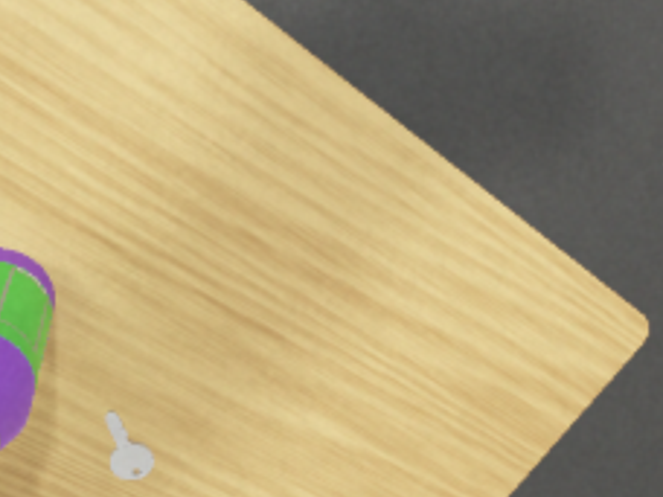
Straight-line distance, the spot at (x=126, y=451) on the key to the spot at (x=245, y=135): 15.6 centimeters.
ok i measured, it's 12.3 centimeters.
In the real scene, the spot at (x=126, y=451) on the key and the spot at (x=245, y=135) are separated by 12.3 centimeters, point to point.
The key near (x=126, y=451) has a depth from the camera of 37 centimeters.
